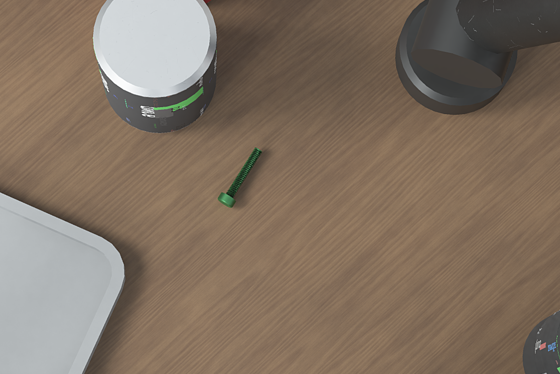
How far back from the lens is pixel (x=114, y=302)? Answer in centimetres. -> 112.1cm
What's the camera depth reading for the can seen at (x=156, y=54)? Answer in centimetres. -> 104.9cm
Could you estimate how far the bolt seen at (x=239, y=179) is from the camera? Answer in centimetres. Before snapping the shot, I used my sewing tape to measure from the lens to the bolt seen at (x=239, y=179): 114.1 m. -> Roughly 114.1cm. The 114.1 m figure must have the wrong number or unit.
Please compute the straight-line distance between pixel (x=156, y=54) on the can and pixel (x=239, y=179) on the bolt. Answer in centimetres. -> 12.7cm
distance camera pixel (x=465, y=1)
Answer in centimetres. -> 104.5cm
